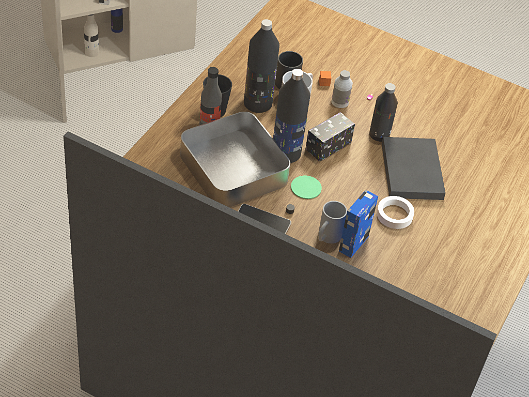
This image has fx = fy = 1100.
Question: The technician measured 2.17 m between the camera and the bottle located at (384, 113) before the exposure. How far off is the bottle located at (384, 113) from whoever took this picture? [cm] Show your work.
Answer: Distance from the camera ≈ 217.0 cm, as given
Answer: 217.0 cm
